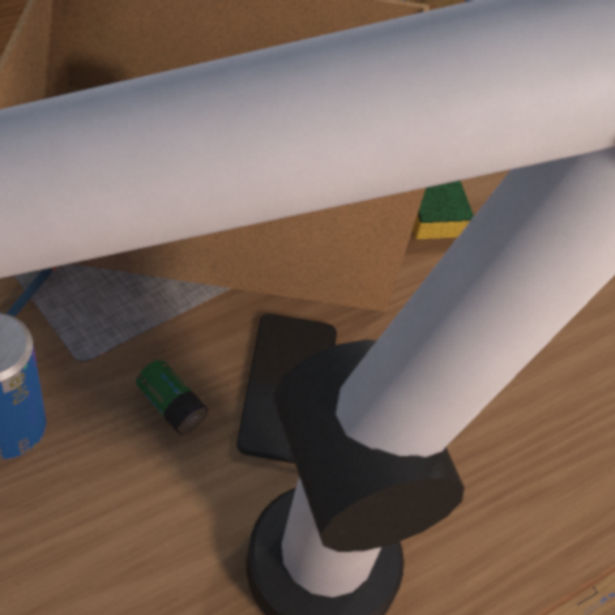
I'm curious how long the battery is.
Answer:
That's around 6.7 centimeters.
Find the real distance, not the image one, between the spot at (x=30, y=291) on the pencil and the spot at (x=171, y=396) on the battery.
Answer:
Looks like 18.5 centimeters.
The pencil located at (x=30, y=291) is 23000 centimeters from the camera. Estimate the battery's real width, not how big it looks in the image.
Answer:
I'd put it at 3.2 centimeters.
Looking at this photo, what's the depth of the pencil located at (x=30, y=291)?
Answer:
I think there's been a mix-up: it looks like 87.8 centimeters, not 23000 centimeters.
